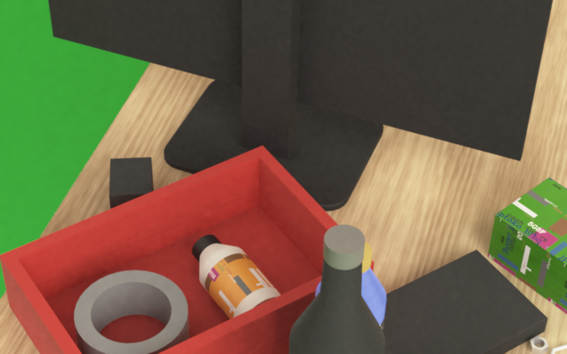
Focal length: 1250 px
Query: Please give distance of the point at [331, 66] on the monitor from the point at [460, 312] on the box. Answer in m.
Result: 0.3 m
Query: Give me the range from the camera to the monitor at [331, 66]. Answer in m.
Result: 1.33 m
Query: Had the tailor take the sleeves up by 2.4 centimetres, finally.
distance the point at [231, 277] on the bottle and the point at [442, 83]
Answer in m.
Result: 0.3 m
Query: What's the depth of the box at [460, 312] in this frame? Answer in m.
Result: 1.23 m
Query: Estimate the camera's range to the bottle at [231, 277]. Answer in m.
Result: 1.21 m
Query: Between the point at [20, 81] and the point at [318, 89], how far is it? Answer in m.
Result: 1.62 m
